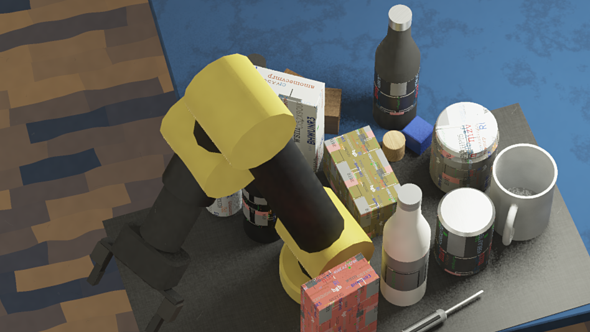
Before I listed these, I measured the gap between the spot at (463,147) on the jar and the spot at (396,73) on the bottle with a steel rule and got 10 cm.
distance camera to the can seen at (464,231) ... 226 cm.
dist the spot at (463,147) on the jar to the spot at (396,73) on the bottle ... 10 cm.
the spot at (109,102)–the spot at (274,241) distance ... 79 cm.
